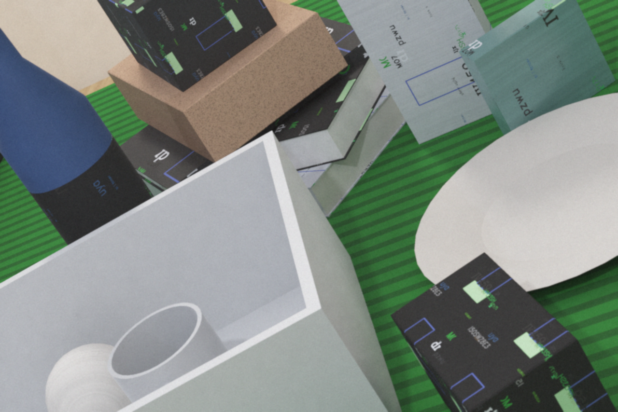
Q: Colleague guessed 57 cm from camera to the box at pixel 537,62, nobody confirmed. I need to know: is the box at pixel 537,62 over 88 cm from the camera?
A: yes
